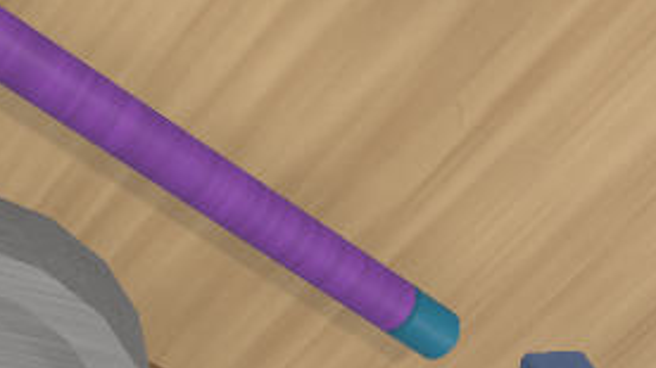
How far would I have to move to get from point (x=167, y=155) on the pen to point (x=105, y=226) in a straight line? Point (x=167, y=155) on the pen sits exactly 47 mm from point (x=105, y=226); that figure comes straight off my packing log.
47 mm
